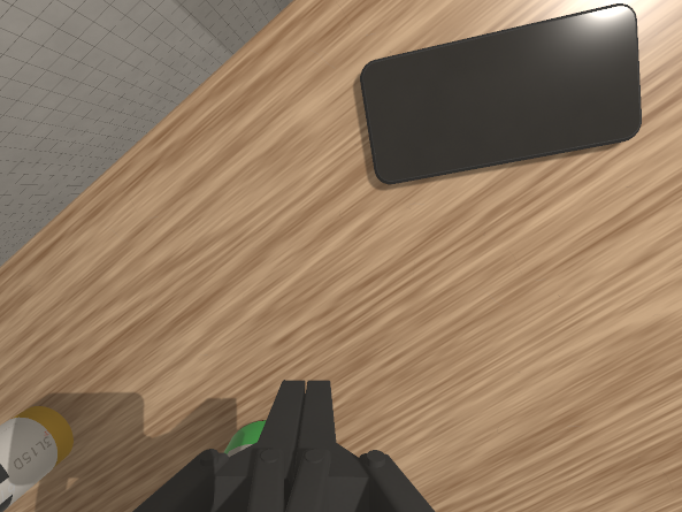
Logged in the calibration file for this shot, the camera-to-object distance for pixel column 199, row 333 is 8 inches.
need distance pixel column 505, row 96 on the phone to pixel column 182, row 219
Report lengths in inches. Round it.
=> It comes to 6 inches.
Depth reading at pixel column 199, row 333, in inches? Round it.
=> That's 8 inches.
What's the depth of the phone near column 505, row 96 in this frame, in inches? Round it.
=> It's 7 inches away.
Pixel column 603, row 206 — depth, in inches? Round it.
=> The depth is 7 inches.
